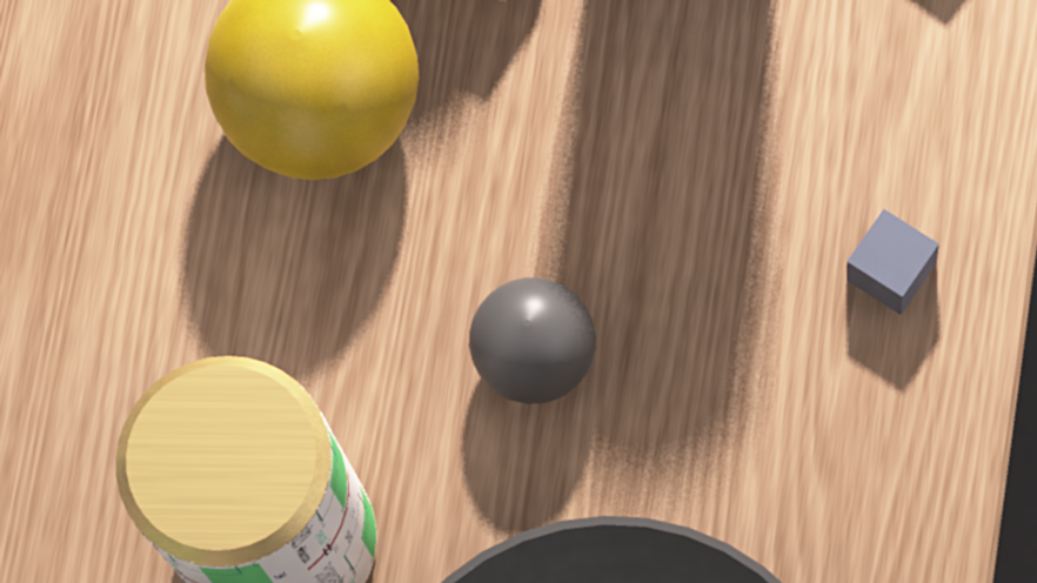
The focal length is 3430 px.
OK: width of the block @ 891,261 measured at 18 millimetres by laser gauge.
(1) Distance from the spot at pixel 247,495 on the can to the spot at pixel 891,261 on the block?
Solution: Approximately 175 millimetres
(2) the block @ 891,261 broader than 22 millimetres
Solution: No
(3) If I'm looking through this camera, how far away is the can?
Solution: Approximately 746 millimetres
